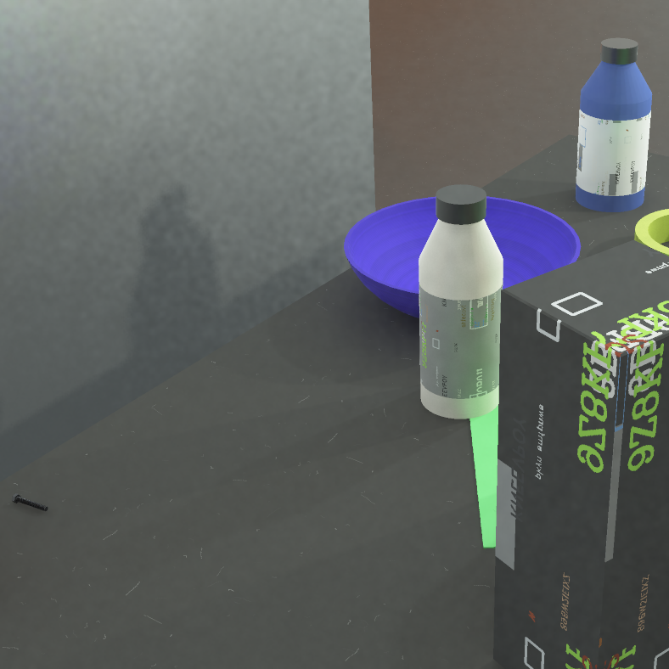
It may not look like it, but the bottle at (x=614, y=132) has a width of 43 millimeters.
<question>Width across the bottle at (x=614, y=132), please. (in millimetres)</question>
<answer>43 millimeters</answer>
